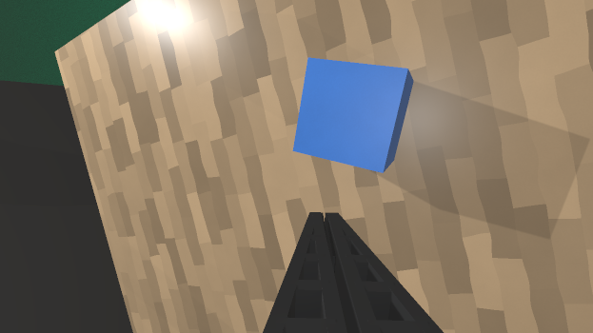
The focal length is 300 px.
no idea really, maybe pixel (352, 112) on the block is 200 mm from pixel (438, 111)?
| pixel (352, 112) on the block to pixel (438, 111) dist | 74 mm |
